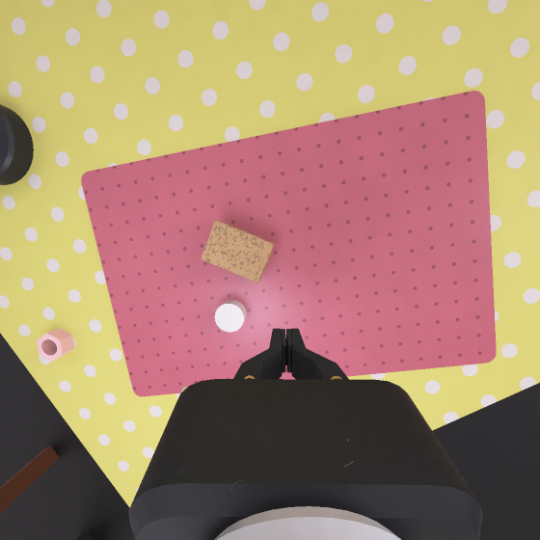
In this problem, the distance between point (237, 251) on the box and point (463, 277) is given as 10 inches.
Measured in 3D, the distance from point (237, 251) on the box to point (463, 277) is 10 inches.
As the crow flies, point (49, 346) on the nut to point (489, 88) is 24 inches.
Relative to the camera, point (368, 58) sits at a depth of 10 inches.
